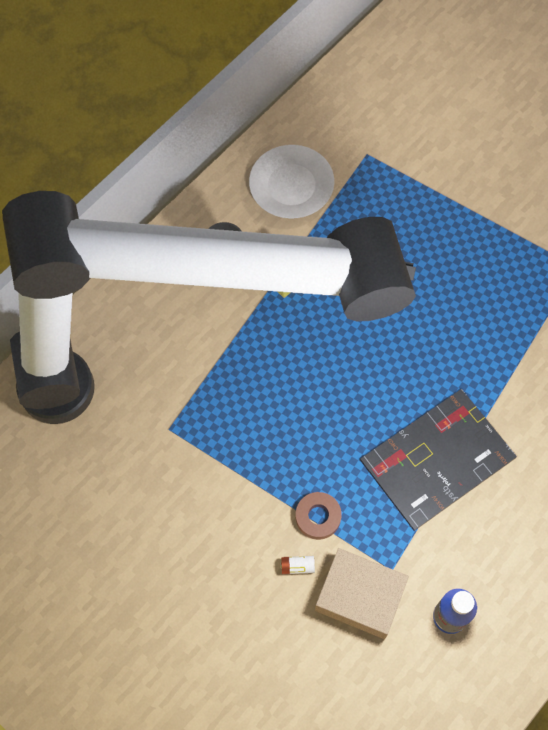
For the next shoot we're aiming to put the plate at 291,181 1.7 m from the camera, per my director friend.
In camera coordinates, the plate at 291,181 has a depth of 1.9 m.
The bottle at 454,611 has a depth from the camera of 1.5 m.
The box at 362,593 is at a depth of 1.6 m.
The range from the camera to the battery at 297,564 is 1.6 m.
